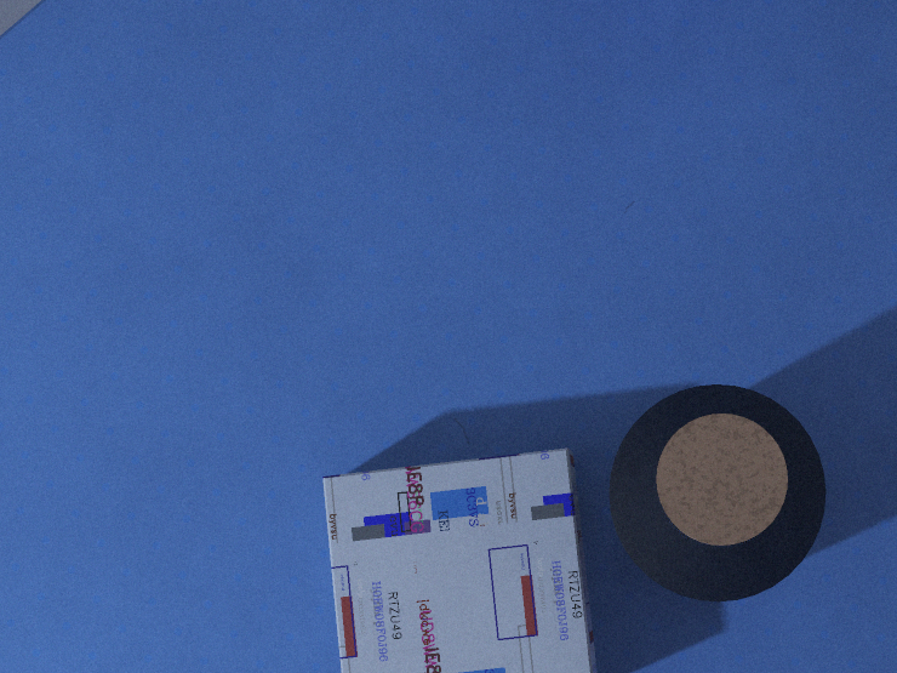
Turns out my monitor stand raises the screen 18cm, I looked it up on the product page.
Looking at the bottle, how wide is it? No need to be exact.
6cm
